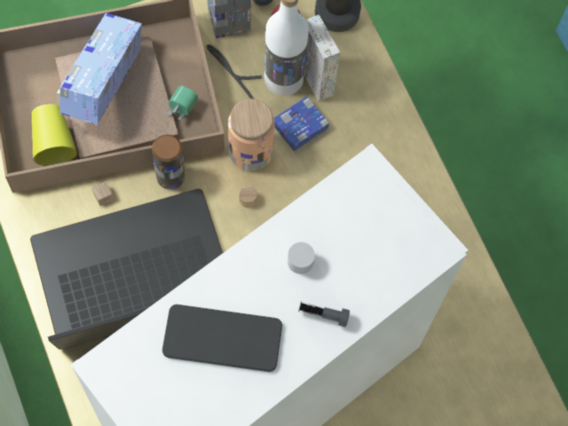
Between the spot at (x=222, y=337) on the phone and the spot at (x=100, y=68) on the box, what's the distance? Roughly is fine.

roughly 0.7 meters

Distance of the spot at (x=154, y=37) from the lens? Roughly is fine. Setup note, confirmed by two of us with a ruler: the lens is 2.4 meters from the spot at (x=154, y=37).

It's 2.4 meters, as stated.

